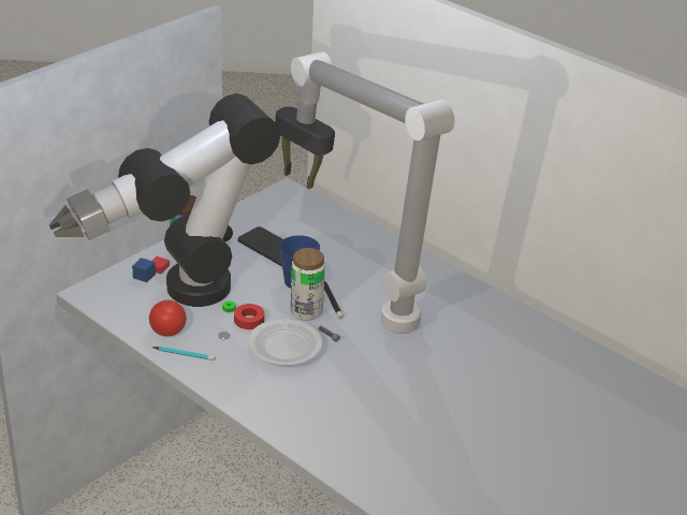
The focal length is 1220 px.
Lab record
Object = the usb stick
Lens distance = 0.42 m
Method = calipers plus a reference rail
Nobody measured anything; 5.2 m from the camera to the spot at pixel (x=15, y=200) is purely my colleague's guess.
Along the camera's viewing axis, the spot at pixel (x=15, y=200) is 2.64 m out.
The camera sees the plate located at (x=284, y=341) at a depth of 2.41 m.
